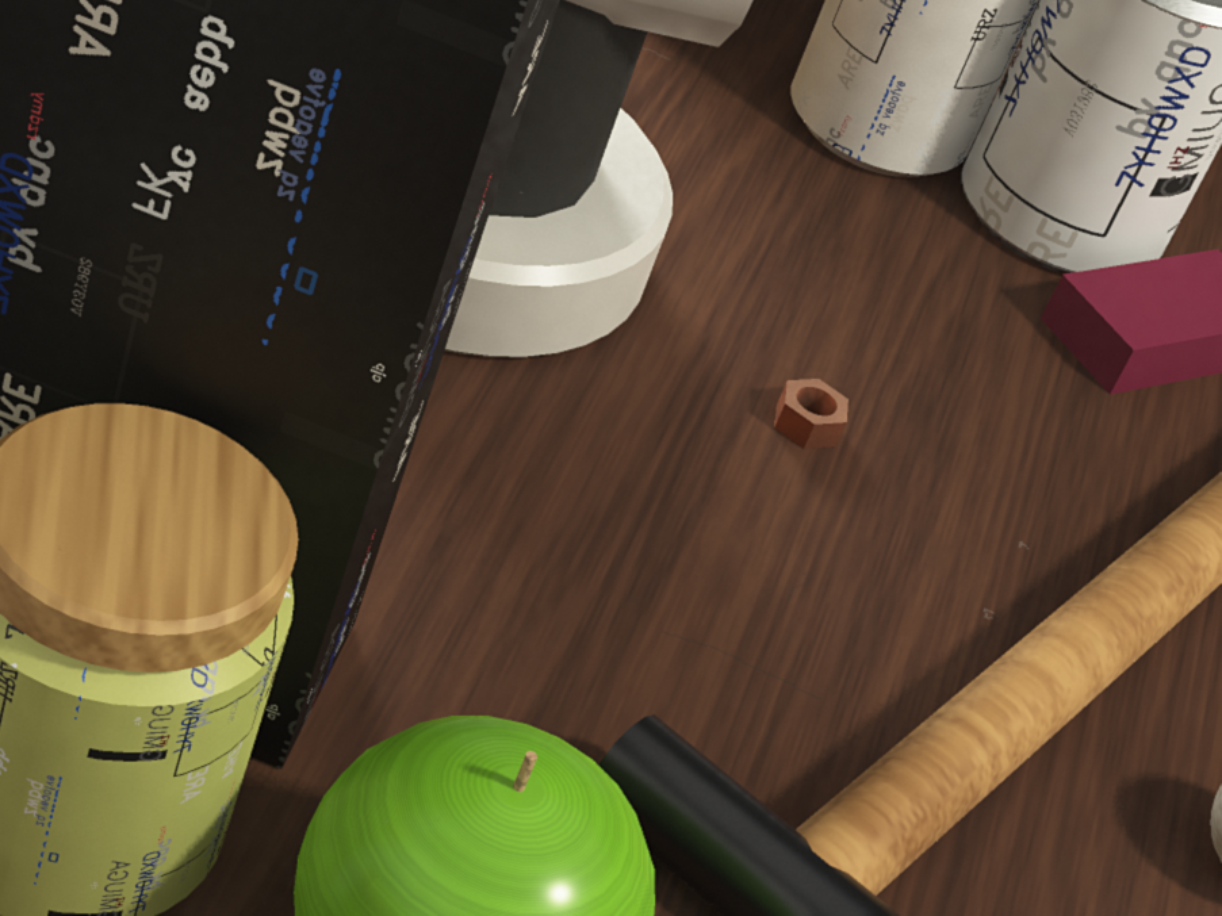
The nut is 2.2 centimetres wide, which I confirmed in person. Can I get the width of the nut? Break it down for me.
True size ≈ 2.2 cm (given)
Answer: 2.2 cm
